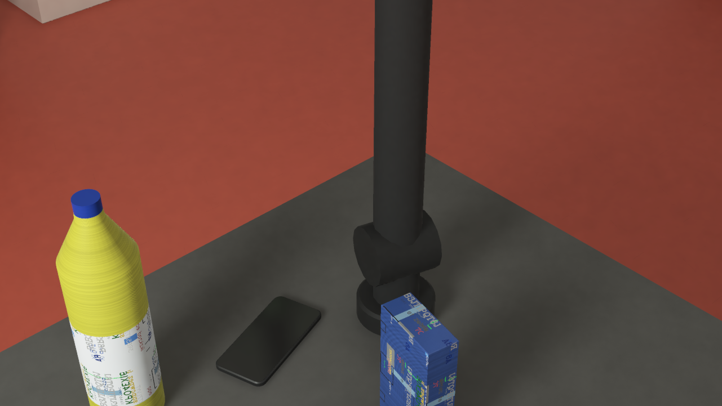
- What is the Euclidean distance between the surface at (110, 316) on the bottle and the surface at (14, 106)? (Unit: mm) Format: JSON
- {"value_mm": 2056}
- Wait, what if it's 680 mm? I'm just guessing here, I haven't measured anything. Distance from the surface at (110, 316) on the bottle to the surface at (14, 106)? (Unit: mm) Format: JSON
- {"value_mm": 2056}
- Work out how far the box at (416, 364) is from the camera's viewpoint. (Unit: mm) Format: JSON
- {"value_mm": 1066}
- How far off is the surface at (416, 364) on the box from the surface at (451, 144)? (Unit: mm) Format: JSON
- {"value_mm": 1747}
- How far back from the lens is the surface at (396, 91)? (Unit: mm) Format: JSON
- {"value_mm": 1101}
